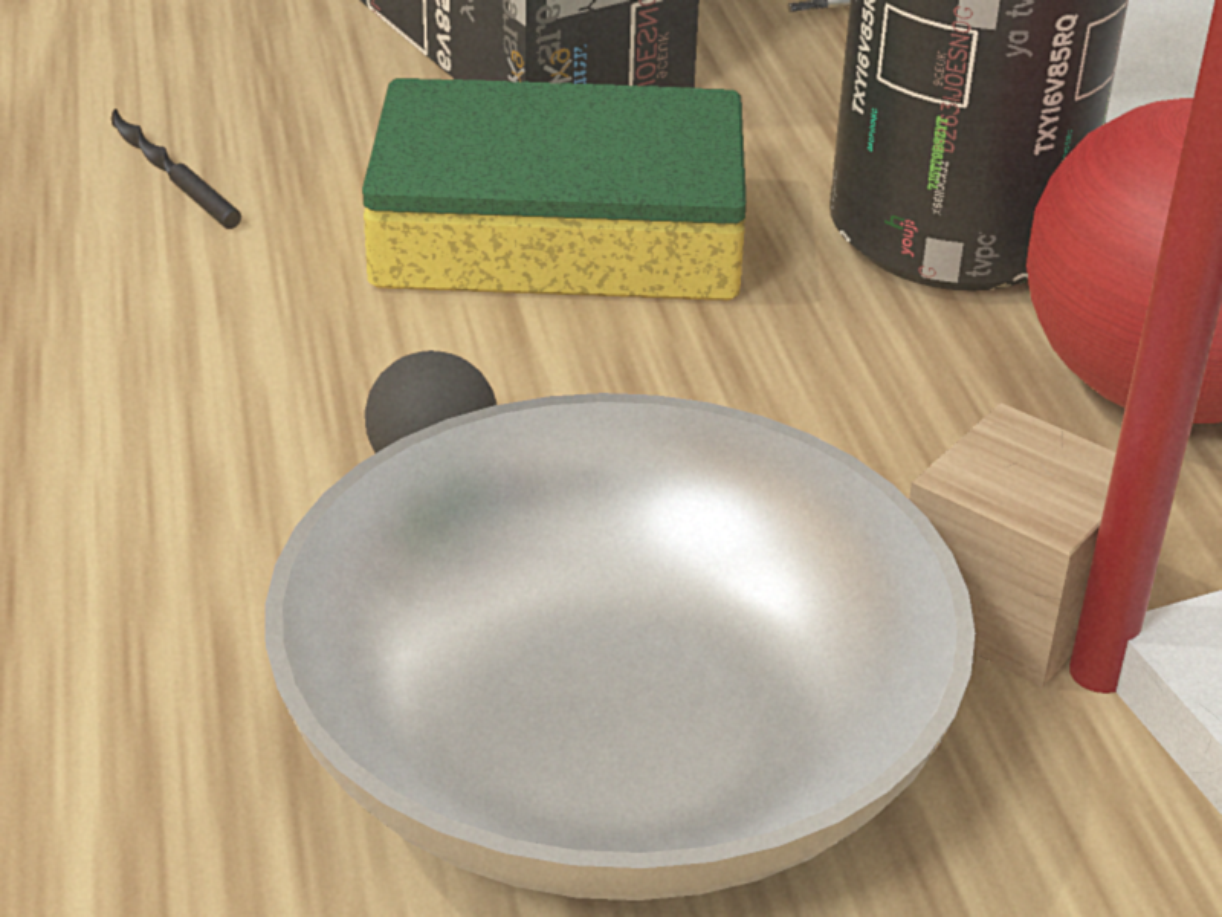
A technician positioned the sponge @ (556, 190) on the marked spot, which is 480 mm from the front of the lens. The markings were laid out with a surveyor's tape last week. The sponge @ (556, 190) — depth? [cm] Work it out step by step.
Distance from the camera ~ 48.0 cm, as given
So the depth is 48.0 cm.
